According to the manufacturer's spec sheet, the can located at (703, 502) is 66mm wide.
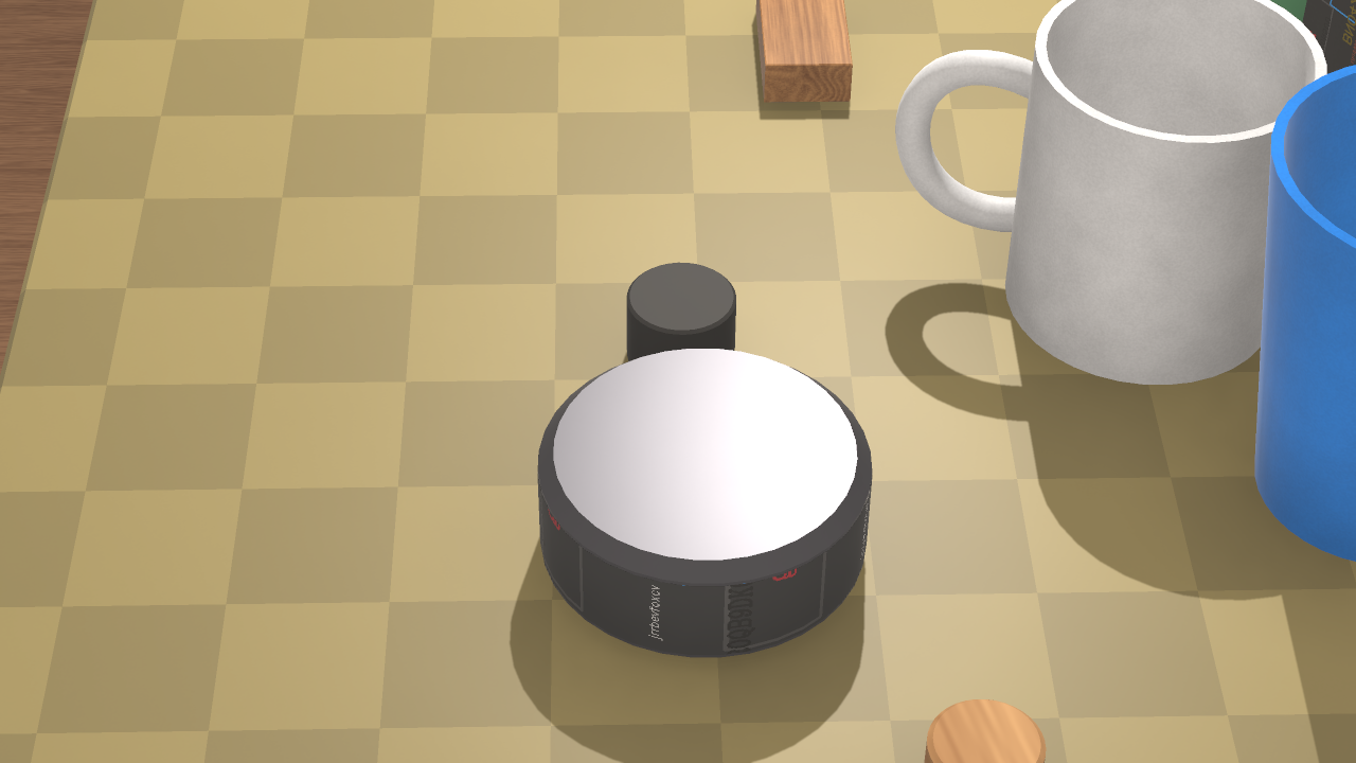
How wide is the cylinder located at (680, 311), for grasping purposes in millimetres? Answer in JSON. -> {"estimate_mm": 24}
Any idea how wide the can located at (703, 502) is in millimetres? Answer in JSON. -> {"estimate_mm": 66}
